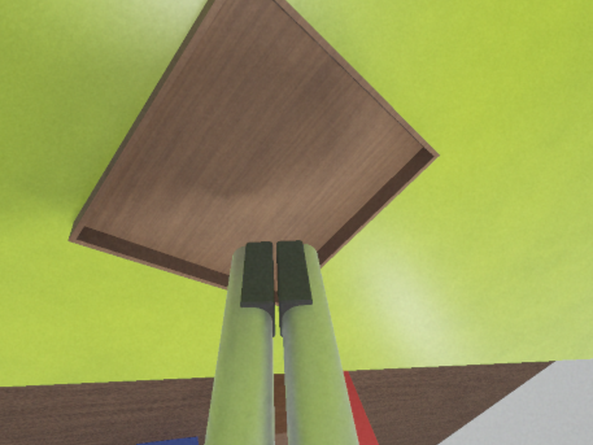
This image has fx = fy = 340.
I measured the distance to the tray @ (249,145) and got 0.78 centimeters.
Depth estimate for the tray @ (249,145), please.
That 0.78 centimeters doesn't fit this picture. I'd estimate 14.3 centimeters.
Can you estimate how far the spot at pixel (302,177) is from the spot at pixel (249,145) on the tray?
Somewhere around 3.1 centimeters.
